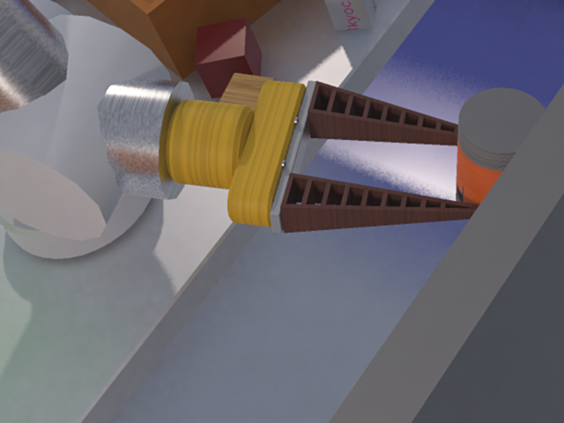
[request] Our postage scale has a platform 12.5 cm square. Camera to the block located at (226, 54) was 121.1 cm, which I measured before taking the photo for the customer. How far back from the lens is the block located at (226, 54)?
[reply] The answer is 121.1 cm.
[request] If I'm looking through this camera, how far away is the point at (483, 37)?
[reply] It's 243.8 cm away.
